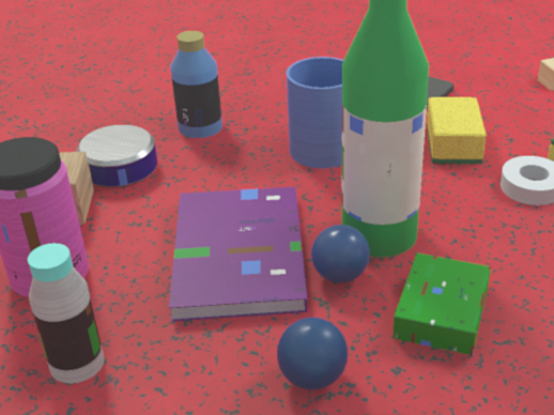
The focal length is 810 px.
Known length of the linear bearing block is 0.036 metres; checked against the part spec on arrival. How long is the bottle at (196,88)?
0.125 metres
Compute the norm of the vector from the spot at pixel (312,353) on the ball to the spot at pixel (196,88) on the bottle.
0.427 metres
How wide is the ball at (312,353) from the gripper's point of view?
0.054 metres
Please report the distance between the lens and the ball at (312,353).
0.619 metres
